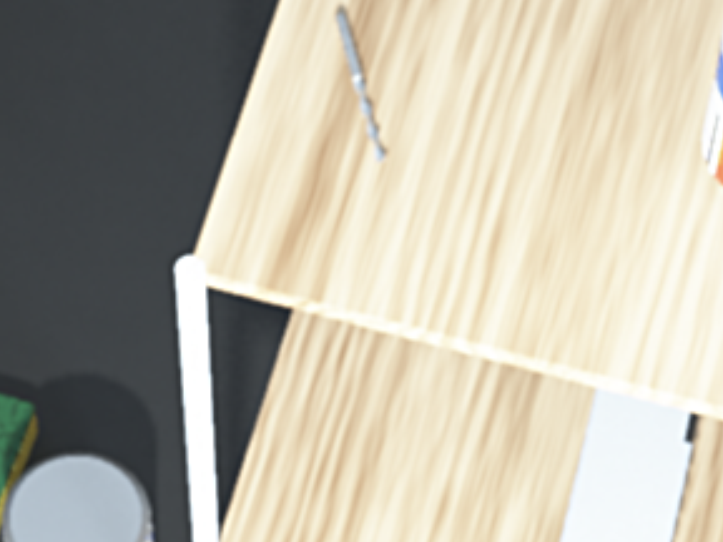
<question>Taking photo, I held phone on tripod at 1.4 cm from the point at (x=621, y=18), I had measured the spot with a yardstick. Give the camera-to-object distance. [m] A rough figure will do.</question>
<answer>1.4 cm can't be right. It looks like about 1.4 metres.</answer>
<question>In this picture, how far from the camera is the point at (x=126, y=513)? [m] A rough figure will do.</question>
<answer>1.9 metres</answer>
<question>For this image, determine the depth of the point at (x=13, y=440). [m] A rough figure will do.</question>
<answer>2 metres</answer>
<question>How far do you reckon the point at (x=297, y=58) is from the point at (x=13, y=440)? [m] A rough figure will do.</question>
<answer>0.6 metres</answer>
